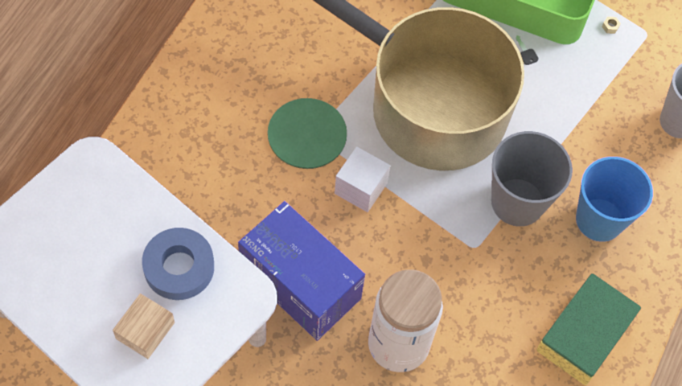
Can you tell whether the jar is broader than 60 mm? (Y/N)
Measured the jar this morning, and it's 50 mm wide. N.
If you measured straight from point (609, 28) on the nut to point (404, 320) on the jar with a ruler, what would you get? Straight line: 418 mm.
